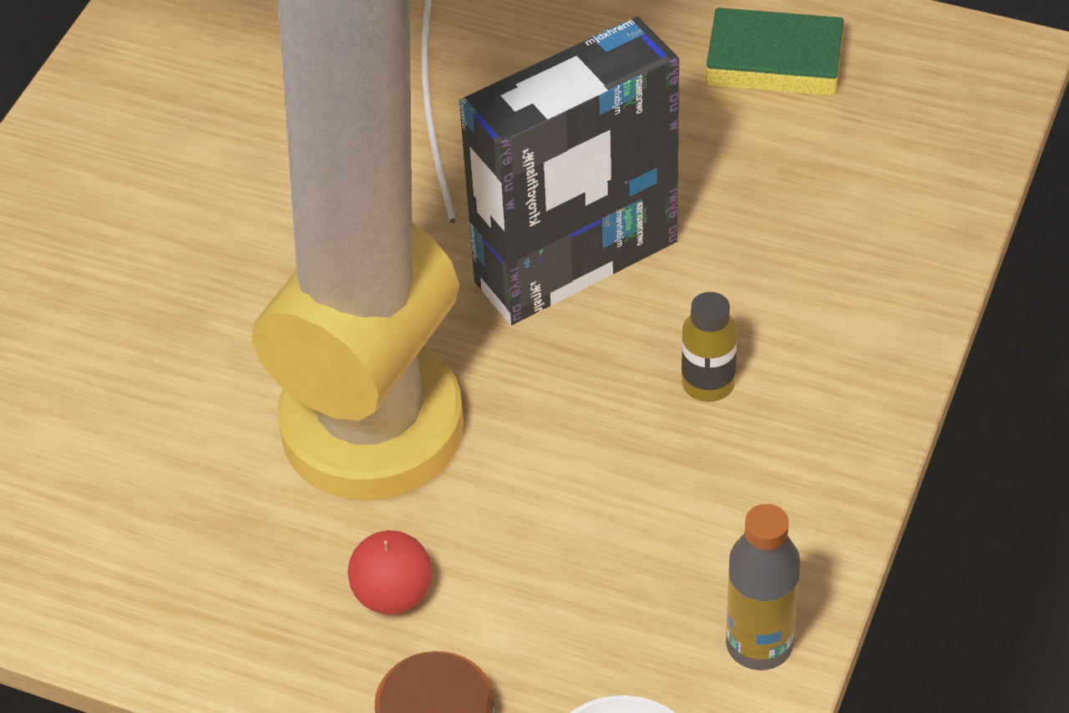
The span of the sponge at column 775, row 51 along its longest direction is 11 cm.
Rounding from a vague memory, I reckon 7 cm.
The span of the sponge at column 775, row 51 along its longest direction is 11 cm.
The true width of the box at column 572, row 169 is 18 cm.
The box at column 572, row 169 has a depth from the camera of 193 cm.
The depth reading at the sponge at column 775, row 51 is 218 cm.
